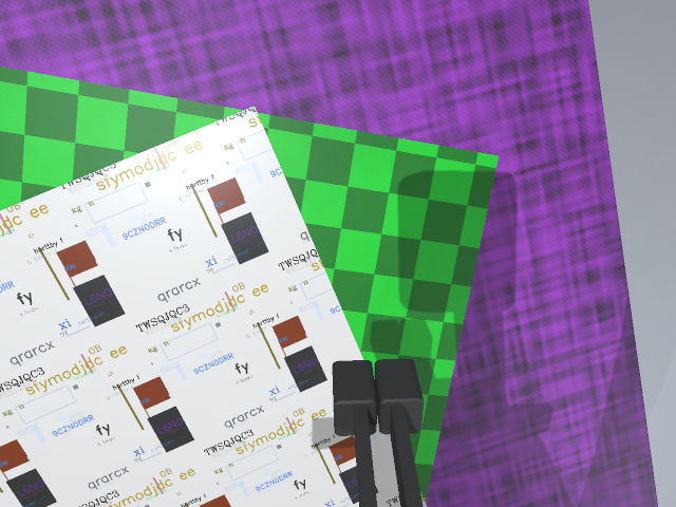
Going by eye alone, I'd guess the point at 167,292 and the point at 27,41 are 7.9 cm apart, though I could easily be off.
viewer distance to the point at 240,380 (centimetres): 21.7
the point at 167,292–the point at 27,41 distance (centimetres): 10.8
